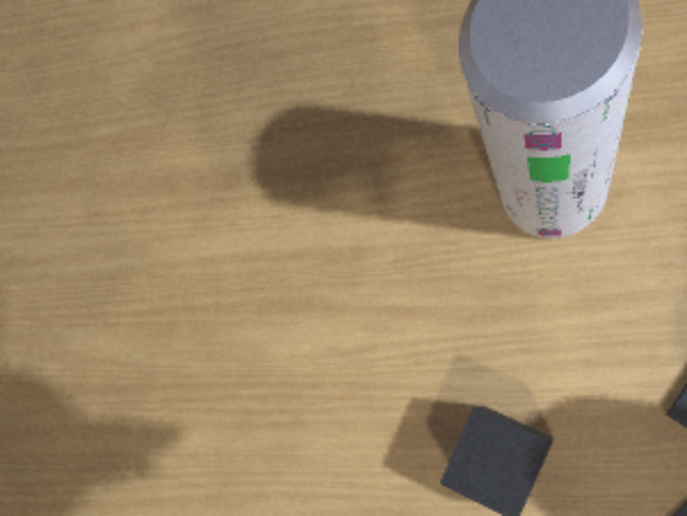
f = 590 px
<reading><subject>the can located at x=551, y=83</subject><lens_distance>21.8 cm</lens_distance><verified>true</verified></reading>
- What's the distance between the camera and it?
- The camera is 21.8 cm from the can located at x=551, y=83.
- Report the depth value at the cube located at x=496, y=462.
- The camera is 30.6 cm from the cube located at x=496, y=462.
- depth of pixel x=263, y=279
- It's 44 cm away.
